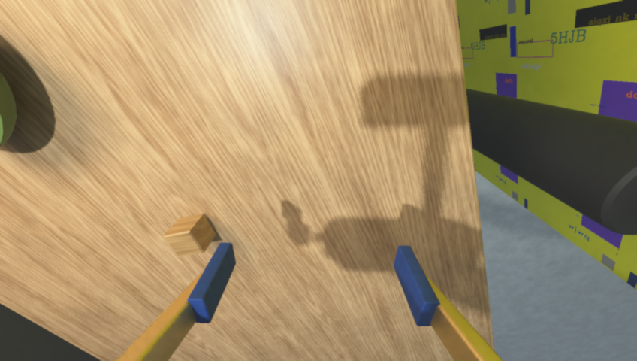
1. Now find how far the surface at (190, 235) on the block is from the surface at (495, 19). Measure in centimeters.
The Euclidean distance from the surface at (190, 235) on the block to the surface at (495, 19) measures 63 cm.
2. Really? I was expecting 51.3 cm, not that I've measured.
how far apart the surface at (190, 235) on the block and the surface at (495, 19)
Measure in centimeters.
The direct distance between the surface at (190, 235) on the block and the surface at (495, 19) works out to 63 cm.
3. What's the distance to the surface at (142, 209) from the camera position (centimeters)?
Along the camera's viewing axis, the surface at (142, 209) is 22.2 cm out.
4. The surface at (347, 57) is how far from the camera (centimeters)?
The distance between the lens and the surface at (347, 57) is 15.3 cm.
